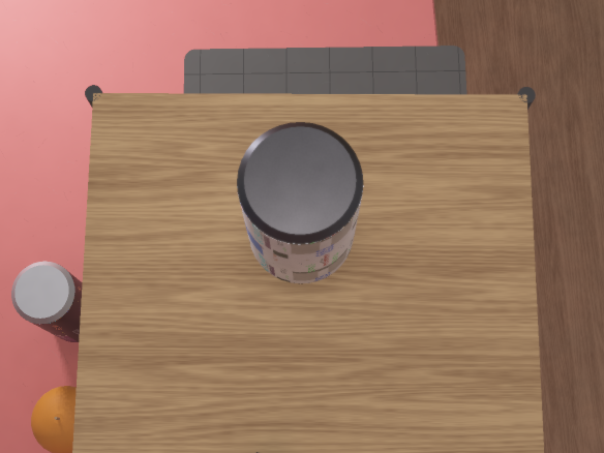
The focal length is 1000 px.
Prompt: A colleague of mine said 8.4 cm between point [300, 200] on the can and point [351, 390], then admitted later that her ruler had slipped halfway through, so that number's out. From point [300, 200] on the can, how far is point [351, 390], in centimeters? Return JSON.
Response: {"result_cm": 15.3}

